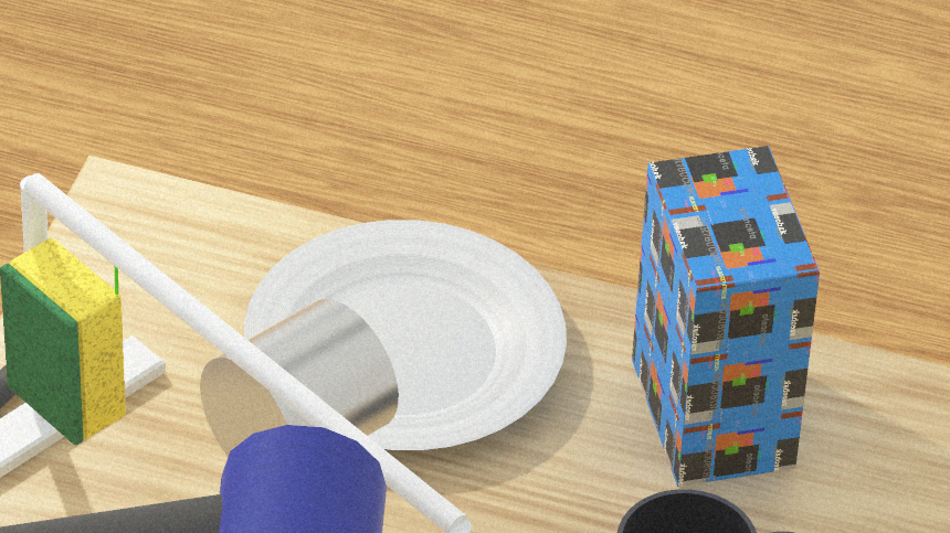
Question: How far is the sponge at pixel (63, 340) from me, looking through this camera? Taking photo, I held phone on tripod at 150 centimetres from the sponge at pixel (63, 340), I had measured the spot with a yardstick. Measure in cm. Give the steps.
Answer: Depth = 150.0 cm (from the question)
So the depth is 150.0 cm.
